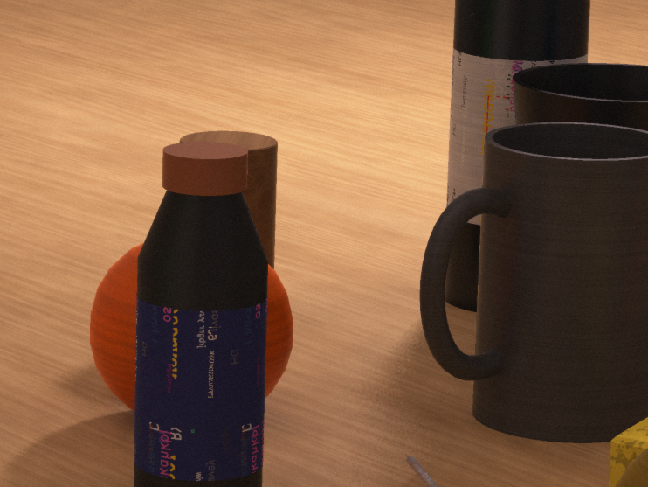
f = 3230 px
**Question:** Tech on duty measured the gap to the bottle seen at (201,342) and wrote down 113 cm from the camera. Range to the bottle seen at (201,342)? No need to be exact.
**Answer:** 113 cm

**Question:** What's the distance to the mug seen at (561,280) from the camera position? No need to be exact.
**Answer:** 124 cm

